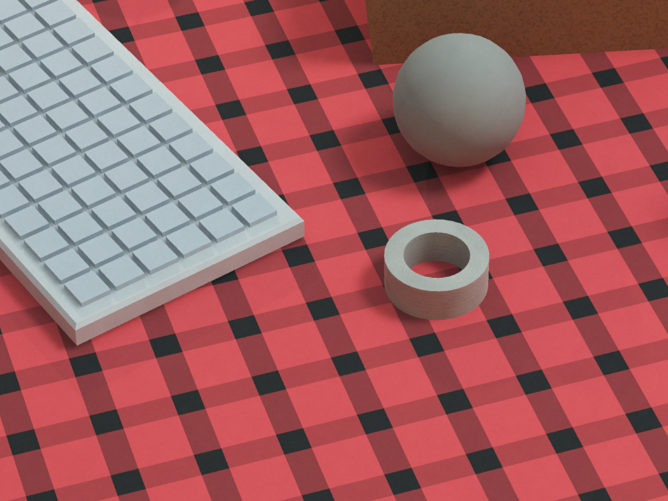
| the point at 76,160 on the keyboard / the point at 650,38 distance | 1 ft |
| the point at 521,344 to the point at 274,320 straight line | 0.4 ft |
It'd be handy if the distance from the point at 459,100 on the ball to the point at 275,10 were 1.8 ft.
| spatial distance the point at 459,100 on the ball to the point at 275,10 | 0.6 ft |
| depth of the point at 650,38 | 4.7 ft |
